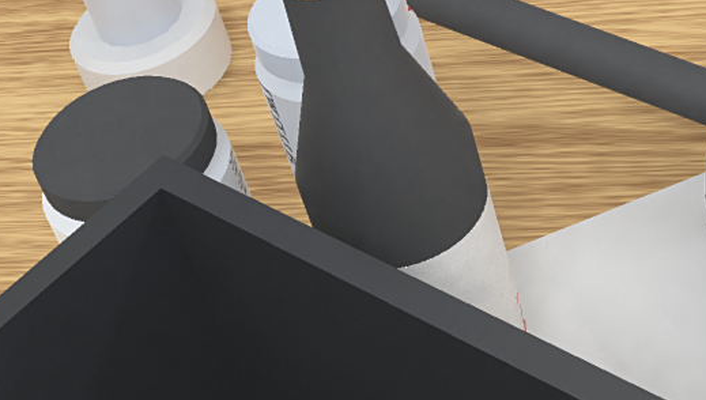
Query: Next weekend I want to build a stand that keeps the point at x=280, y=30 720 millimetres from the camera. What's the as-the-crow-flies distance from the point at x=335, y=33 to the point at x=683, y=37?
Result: 315 millimetres.
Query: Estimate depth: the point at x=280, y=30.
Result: 634 millimetres.
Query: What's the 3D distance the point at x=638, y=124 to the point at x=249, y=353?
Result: 255 millimetres.
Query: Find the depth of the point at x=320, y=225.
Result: 592 millimetres.
